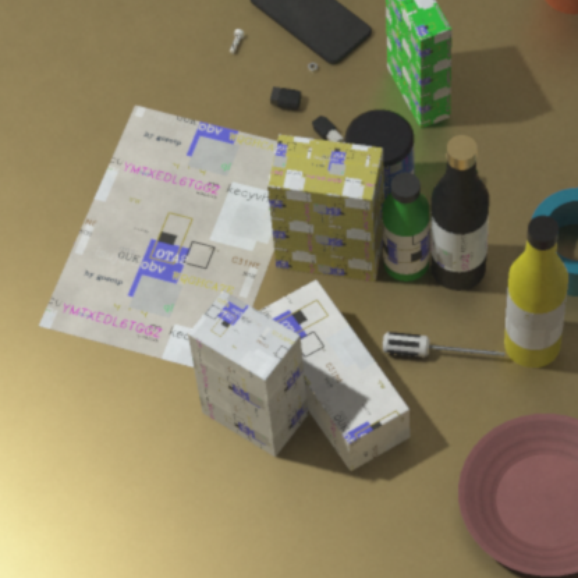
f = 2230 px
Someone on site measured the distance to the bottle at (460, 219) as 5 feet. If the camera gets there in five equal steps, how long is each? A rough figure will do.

1 foot

